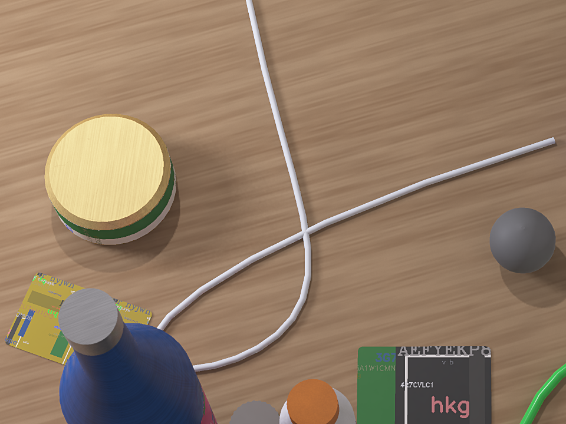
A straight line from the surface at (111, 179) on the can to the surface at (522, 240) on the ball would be 27 cm long.
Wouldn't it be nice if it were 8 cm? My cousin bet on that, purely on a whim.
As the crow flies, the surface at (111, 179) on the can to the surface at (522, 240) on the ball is 27 cm.
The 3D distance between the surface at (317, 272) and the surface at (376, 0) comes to 21 cm.
